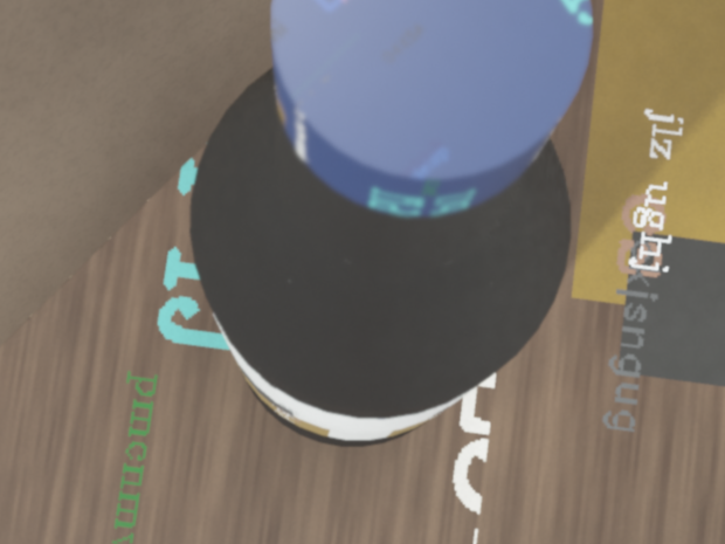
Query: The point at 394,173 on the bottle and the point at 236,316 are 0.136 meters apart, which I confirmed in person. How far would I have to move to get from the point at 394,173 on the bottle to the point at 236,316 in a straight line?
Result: 0.136 meters
